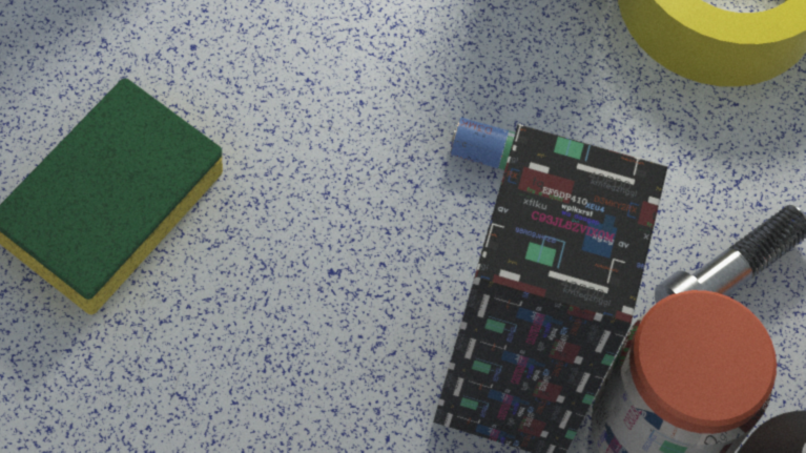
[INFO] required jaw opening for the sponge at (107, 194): 7 cm
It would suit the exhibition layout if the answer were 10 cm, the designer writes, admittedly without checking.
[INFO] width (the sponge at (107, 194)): 7 cm
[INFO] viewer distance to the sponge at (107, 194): 96 cm
